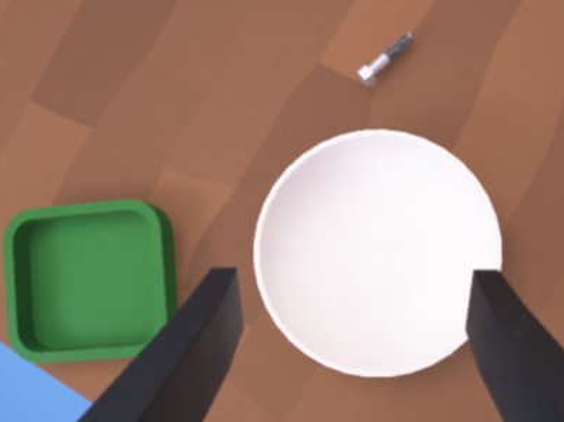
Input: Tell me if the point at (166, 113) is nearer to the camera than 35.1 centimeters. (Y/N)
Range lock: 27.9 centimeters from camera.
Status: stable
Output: Y
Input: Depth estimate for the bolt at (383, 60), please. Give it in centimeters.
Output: 24.6 centimeters
